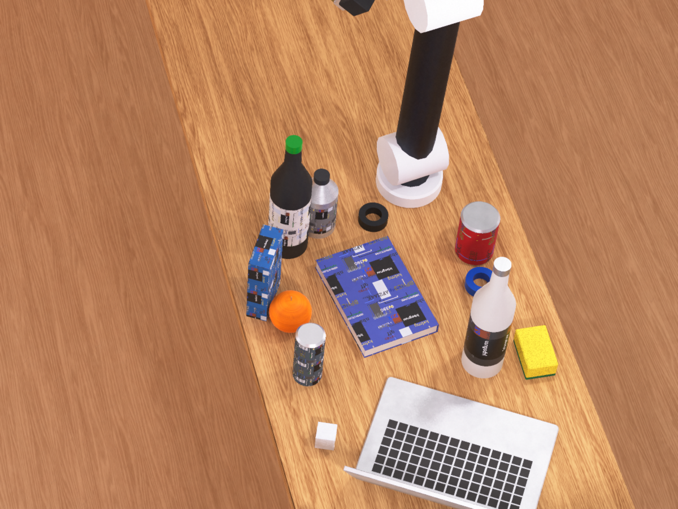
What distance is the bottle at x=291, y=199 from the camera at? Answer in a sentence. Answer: The bottle at x=291, y=199 sits 3.6 m from the camera.
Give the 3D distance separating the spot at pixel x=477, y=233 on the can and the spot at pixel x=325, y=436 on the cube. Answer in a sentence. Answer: Going straight from the spot at pixel x=477, y=233 on the can to the spot at pixel x=325, y=436 on the cube covers 0.49 m.
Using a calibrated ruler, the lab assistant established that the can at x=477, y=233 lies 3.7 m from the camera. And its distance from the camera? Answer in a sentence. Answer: Relative to the camera, the can at x=477, y=233 sits at a depth of 3.7 m.
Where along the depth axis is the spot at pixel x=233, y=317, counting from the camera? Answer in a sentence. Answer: The camera is separated from the spot at pixel x=233, y=317 by 4.55 m.
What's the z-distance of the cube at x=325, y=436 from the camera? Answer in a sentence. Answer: The camera is separated from the cube at x=325, y=436 by 3.51 m.
